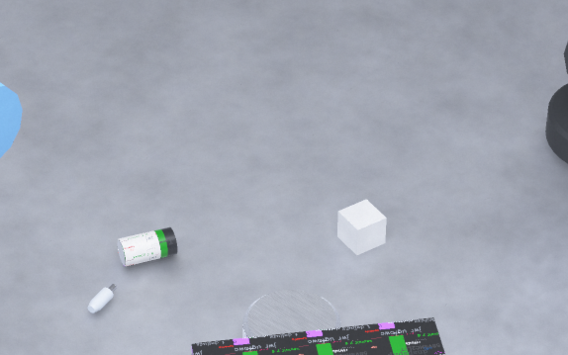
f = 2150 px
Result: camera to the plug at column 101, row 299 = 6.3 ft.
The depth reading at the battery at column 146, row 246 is 6.4 ft.
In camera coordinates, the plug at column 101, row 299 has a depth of 6.3 ft.
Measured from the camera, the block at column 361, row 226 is 6.5 ft away.
